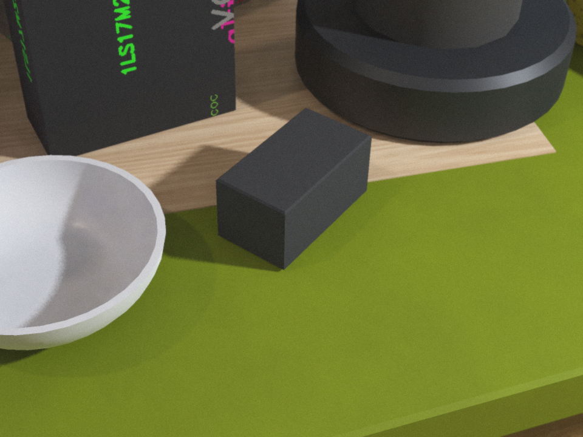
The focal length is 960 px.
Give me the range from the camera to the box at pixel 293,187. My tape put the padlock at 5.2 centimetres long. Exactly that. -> The camera is 37.1 centimetres from the box at pixel 293,187.
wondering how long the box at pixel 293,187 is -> Around 6.9 centimetres, longest side.
